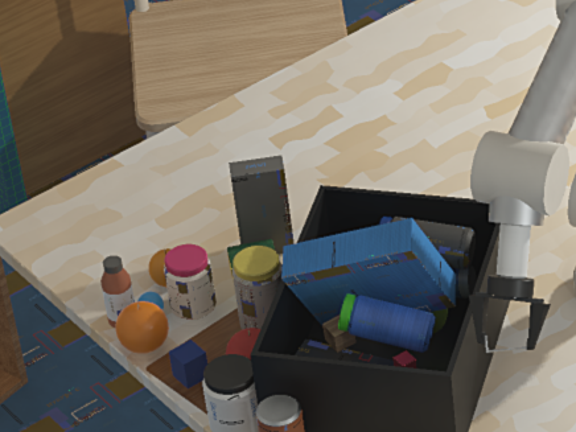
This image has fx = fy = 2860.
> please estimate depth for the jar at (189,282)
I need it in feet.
approx. 14.6 feet
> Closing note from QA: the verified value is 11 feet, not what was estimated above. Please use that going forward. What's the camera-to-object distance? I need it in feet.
11 feet
